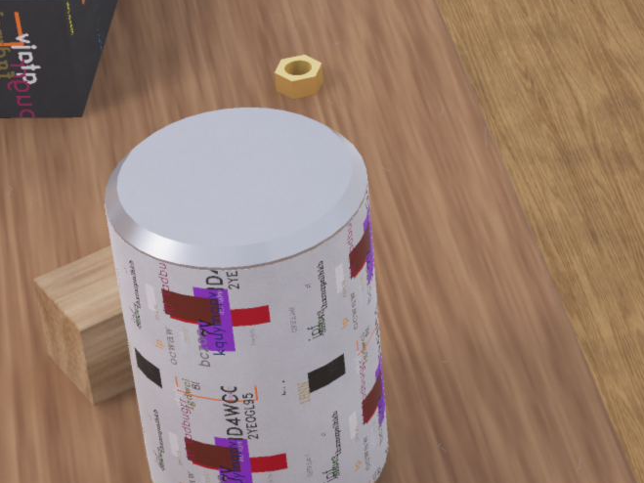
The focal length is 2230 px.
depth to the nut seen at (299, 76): 33.4 inches
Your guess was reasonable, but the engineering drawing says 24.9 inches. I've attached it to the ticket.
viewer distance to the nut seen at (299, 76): 24.9 inches
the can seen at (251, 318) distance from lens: 17.9 inches
